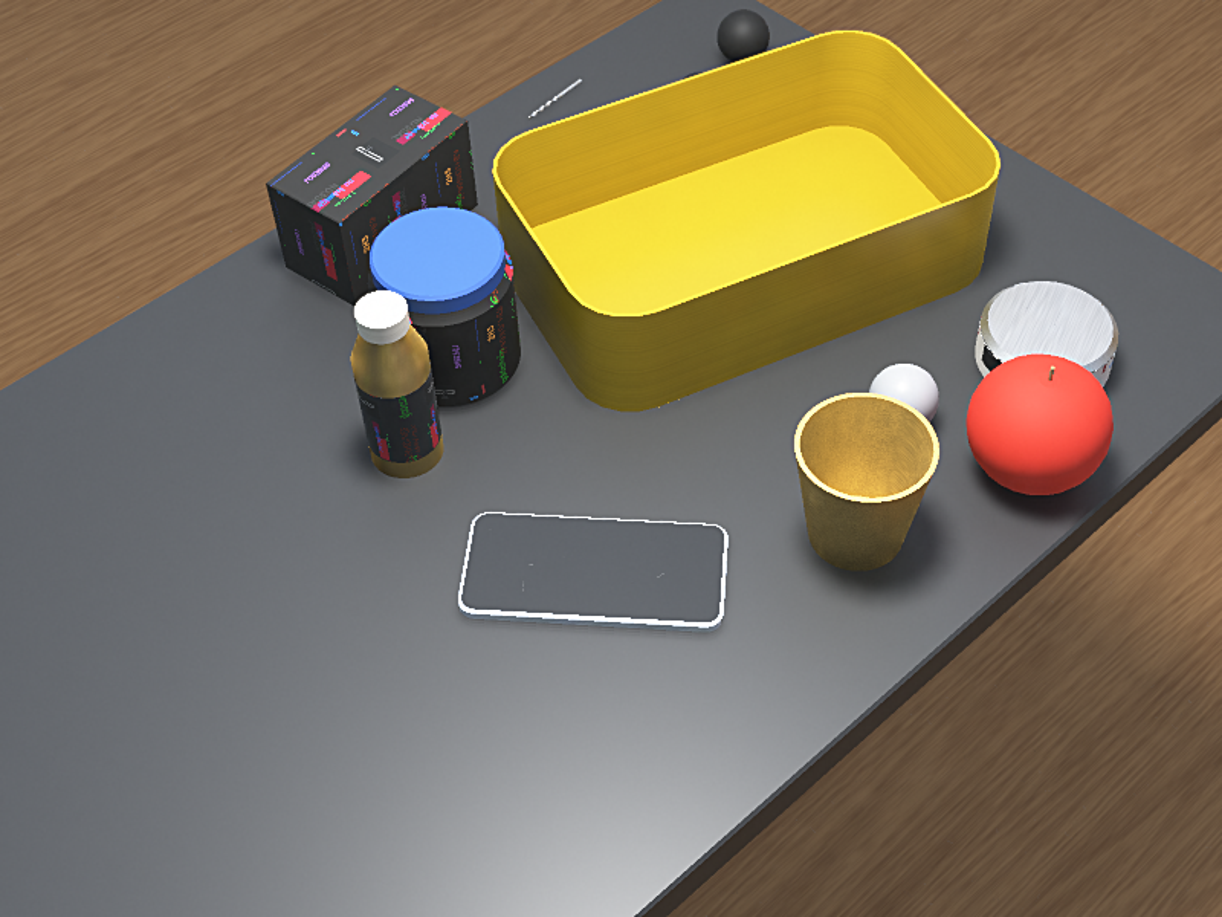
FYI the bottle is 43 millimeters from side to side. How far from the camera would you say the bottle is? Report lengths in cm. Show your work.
Real size = 4.3 cm (given)
Endpoints: (358, 391), (431, 377)
Size in pixels = √((431 - 358)² + (391 - 377)²) = 74 px
Focal length ≈ 1720 px
Distance from the camera = focal length × real size / size in pixels = 1720 × 4.3 / 74 = 99.9 cm
